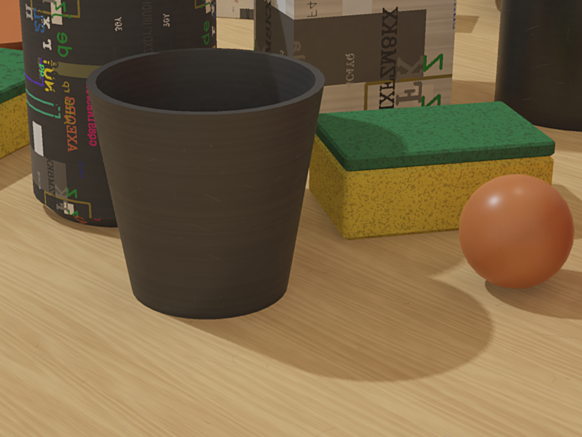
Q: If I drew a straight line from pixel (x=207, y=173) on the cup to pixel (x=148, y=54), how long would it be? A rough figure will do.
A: 3 inches
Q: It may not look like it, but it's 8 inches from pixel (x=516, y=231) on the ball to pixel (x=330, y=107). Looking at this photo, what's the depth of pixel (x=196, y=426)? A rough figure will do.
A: 14 inches
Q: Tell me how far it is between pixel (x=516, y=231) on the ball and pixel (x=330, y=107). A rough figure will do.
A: 8 inches
